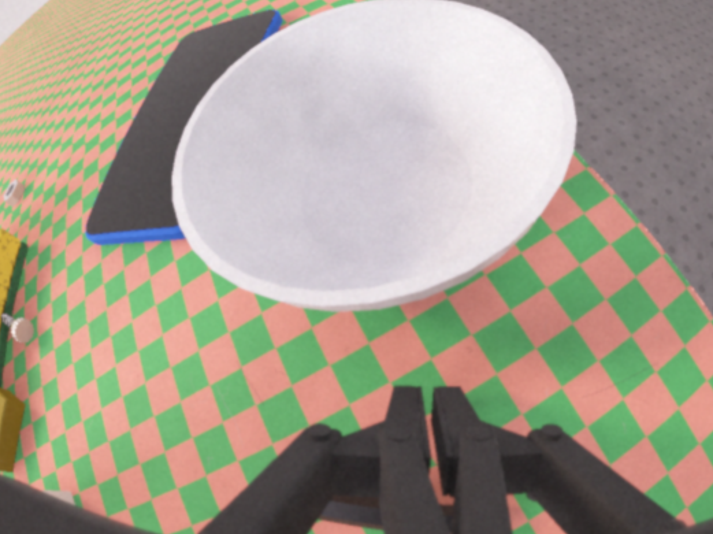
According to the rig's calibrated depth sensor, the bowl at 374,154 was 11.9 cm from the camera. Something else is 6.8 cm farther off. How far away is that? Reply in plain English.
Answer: Going by the figure you gave, it's 18.7 cm.
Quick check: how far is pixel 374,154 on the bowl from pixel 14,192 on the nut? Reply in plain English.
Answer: Measured point to point, pixel 374,154 on the bowl and pixel 14,192 on the nut are 21.5 cm apart.
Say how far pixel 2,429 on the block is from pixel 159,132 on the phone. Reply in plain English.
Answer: Straight-line distance, pixel 2,429 on the block to pixel 159,132 on the phone: 13.7 cm.
